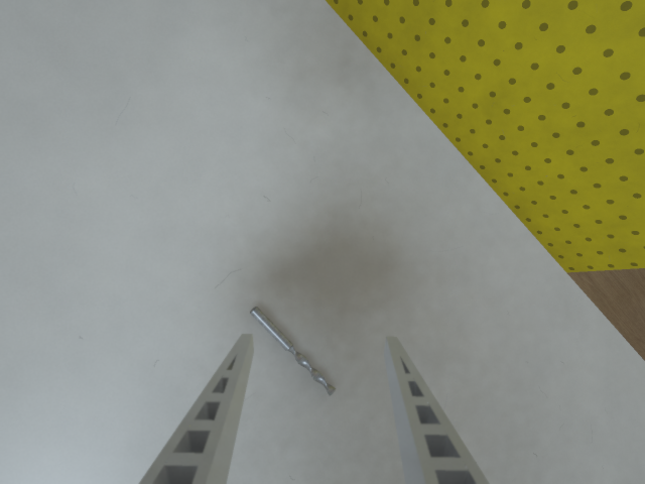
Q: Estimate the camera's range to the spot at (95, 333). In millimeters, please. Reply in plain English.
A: 151 mm.
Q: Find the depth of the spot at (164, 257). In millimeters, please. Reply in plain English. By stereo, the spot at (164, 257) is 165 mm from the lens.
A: The stated value is 165 mm.
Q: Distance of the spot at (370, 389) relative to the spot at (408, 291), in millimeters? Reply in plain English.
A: It comes to 60 mm.
